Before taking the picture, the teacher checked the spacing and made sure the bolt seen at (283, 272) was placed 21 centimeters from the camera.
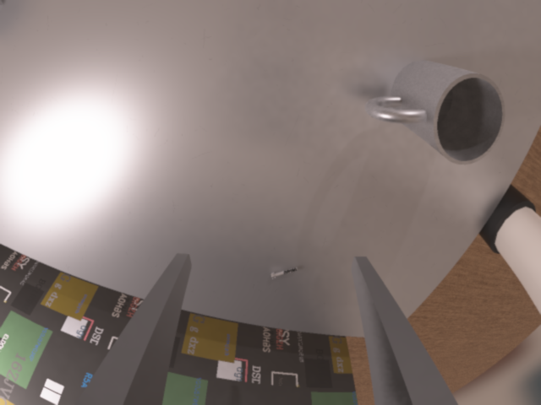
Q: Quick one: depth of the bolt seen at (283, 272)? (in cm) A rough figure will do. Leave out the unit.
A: 21
